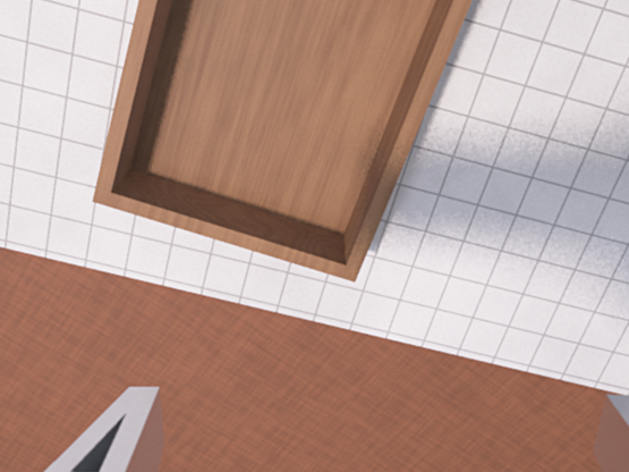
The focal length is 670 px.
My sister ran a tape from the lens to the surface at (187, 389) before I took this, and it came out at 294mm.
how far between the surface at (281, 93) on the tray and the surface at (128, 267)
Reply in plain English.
The segment joining the surface at (281, 93) on the tray and the surface at (128, 267) has a length of 95mm.
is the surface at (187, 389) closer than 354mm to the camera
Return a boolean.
true
